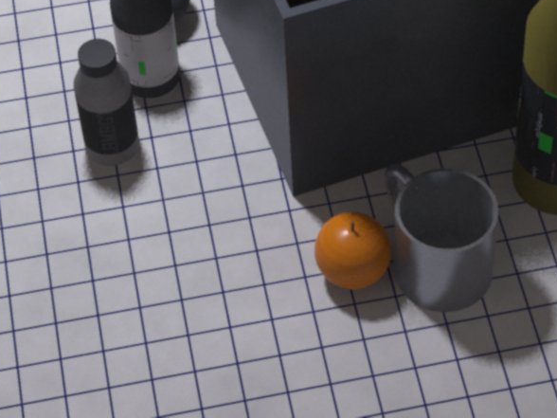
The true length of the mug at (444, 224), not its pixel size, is 0.11 meters.
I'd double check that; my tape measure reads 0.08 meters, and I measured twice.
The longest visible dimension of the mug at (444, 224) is 0.08 meters.
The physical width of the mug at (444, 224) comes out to 0.05 meters.
